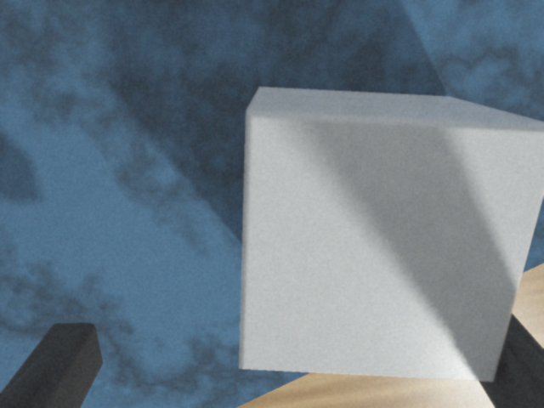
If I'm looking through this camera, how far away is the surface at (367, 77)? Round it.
11 cm.

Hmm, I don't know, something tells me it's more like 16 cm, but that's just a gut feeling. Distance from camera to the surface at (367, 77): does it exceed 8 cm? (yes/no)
Yes.

